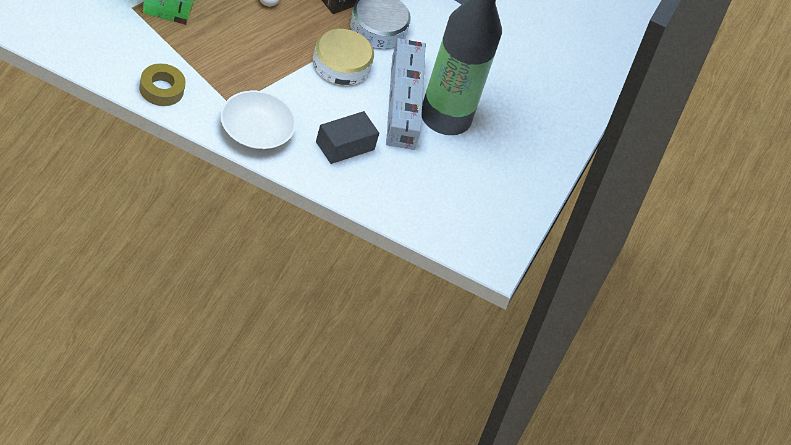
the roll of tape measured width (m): 0.06
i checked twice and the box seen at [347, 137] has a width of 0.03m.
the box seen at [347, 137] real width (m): 0.03
